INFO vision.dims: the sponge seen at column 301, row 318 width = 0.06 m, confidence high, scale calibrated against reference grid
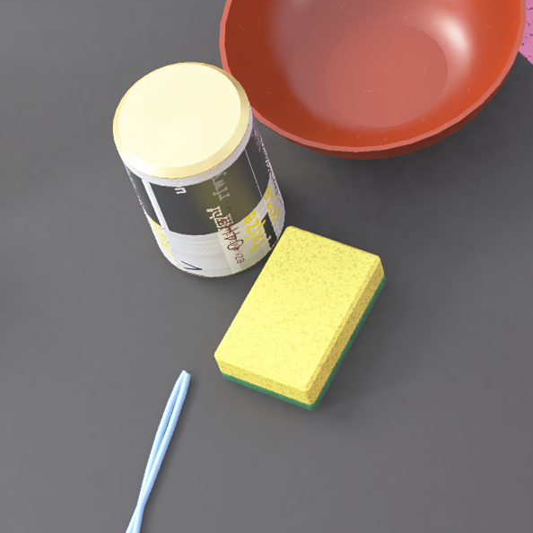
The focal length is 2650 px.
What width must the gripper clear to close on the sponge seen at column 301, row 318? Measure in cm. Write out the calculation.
Actual size = 6.0 cm (given)
So the width is 6.0 cm.
